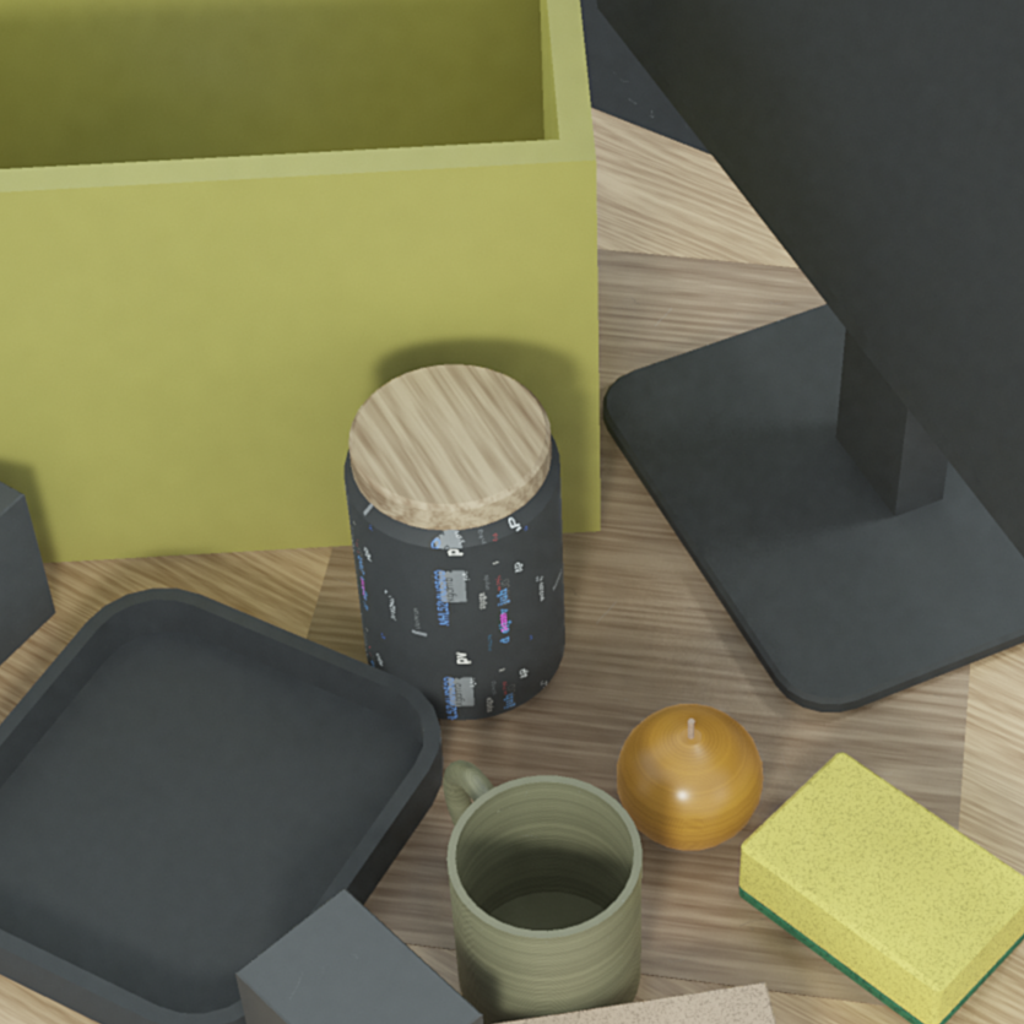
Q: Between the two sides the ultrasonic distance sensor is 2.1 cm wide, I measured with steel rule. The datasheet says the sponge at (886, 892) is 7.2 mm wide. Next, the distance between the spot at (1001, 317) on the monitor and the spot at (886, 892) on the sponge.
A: about 22.6 cm
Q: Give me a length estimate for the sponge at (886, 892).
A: about 10.5 cm
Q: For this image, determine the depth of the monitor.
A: about 96.2 cm
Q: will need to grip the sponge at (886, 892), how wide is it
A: It looks closer to 7.2 cm, so I'd double-check that 7.2 mm.
